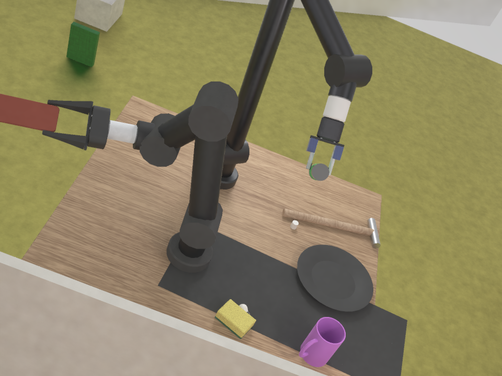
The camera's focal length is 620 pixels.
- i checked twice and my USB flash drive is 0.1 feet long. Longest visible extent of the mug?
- My estimate is 0.4 feet.
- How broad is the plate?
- 0.8 feet or so.
